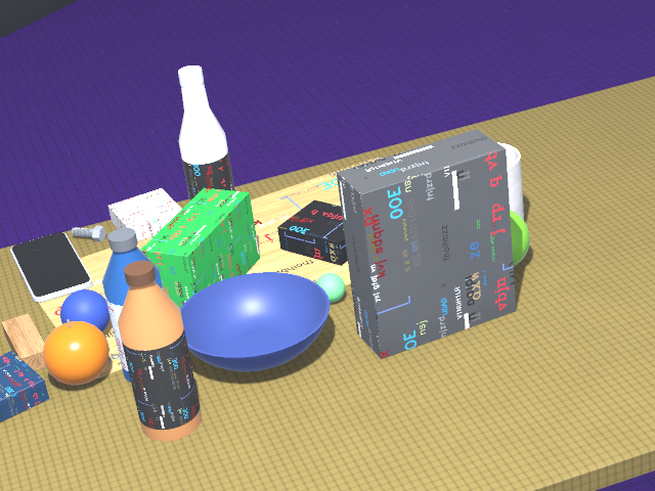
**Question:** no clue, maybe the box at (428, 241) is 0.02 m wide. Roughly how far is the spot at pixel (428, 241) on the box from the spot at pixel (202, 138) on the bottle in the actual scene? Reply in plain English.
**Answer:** The Euclidean distance from the spot at pixel (428, 241) on the box to the spot at pixel (202, 138) on the bottle measures 0.39 m.

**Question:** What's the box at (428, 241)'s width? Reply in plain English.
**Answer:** The width across the box at (428, 241) works out to 0.18 m.

